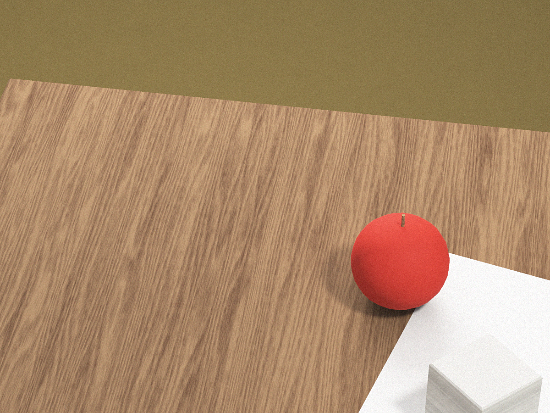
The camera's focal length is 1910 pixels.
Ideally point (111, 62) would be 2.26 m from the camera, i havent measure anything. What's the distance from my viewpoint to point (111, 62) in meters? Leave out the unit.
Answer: 2.79
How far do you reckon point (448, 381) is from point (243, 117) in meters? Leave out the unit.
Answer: 0.4
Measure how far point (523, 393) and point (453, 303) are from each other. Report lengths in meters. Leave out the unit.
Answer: 0.15
